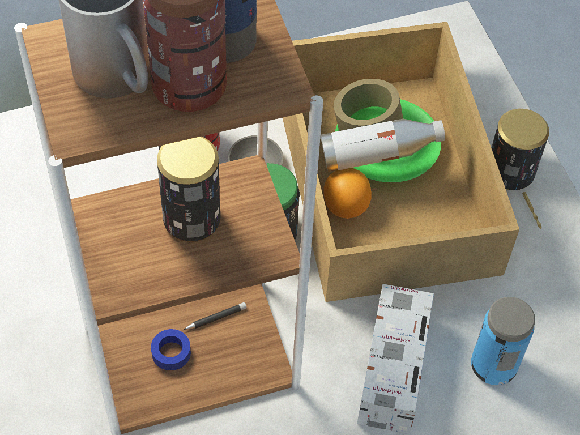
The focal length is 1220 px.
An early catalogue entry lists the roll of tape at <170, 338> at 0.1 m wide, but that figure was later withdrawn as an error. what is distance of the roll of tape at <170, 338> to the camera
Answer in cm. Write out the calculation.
True size: about 5.2 cm
Opposite edges: (151, 349), (190, 349)
Size in pixels = 190 - 151 = 39 px
Depth = focal length * true size / size in pixels = 1220 * 5.2 / 39 = 162.7 cm
